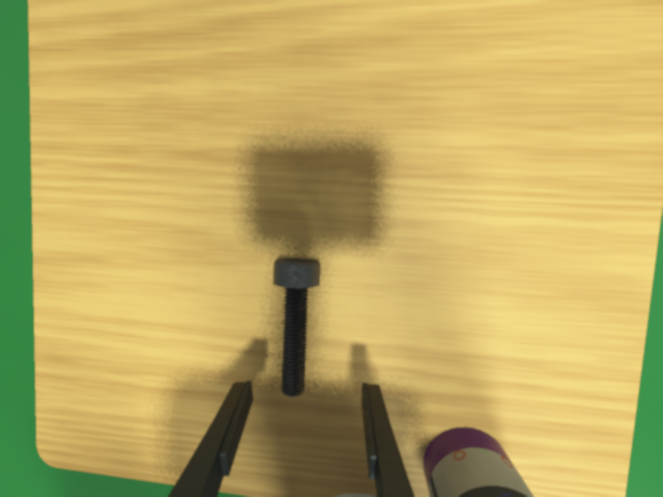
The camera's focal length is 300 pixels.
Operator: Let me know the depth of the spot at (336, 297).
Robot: 15.7 cm
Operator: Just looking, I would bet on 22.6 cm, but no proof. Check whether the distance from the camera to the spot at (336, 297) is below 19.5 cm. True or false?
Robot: True
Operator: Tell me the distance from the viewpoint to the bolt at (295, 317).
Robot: 14.3 cm
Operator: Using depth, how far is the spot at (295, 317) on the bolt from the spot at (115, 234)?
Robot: 11.5 cm
